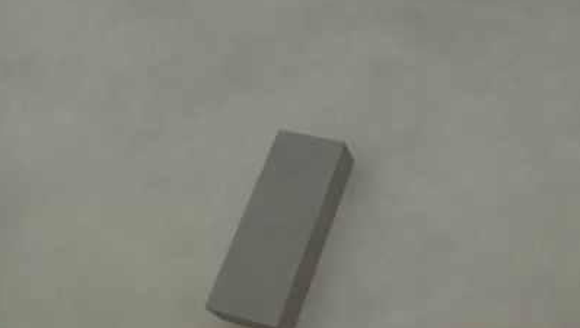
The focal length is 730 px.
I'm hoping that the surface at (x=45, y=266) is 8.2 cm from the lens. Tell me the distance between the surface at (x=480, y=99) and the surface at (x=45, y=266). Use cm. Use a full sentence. As the crow flies, the surface at (x=480, y=99) to the surface at (x=45, y=266) is 19.4 cm.
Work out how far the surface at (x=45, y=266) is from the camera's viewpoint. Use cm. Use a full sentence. The distance between the lens and the surface at (x=45, y=266) is 32.6 cm.
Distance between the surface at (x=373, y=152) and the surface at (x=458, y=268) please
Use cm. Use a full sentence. The Euclidean distance from the surface at (x=373, y=152) to the surface at (x=458, y=268) measures 6.2 cm.
